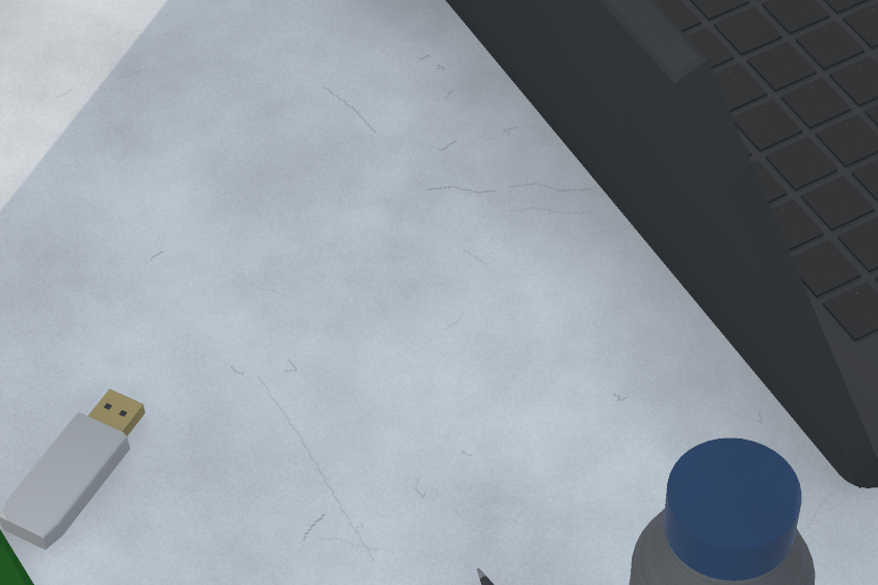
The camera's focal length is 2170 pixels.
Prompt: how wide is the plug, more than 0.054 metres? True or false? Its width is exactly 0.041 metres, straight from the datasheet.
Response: False.

